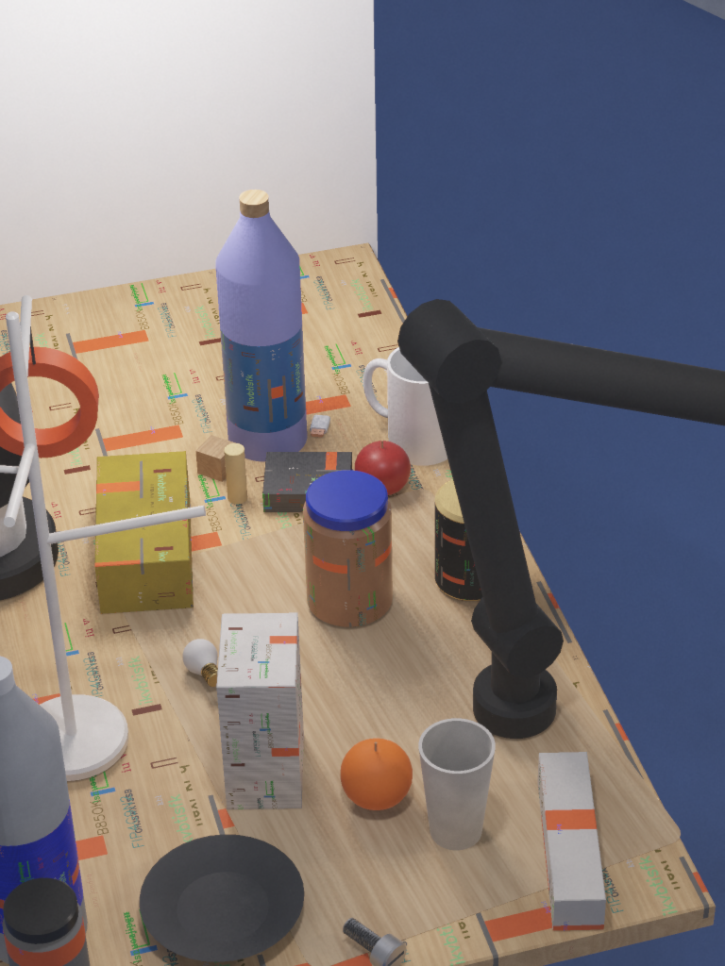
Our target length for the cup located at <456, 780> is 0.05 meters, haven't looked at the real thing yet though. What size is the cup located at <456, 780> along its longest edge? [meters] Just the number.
0.12

